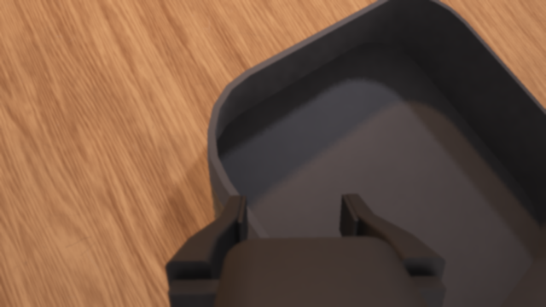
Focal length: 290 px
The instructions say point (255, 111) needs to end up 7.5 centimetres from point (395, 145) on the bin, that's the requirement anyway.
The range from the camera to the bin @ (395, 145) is 30.9 centimetres.
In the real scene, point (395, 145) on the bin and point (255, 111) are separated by 15 centimetres, point to point.
